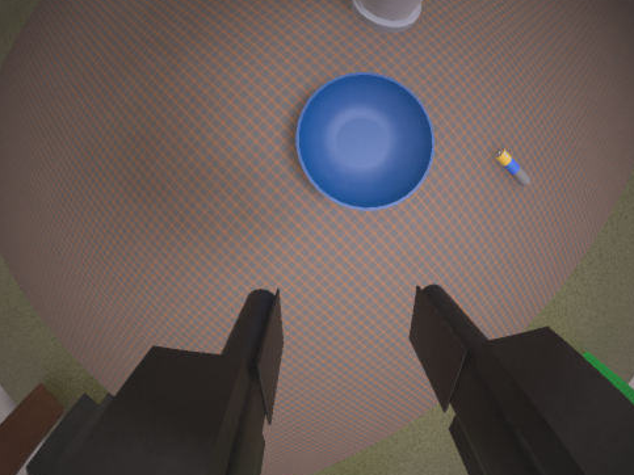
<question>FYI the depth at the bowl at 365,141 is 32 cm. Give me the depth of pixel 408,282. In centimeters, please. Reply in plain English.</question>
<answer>The depth is 37 cm.</answer>
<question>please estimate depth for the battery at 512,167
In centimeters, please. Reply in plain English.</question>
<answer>That's 31 cm.</answer>
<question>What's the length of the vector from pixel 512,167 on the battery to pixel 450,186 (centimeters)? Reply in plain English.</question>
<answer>Straight line: 10 cm.</answer>
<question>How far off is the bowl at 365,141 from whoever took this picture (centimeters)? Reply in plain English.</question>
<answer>Using the given value, 32 cm.</answer>
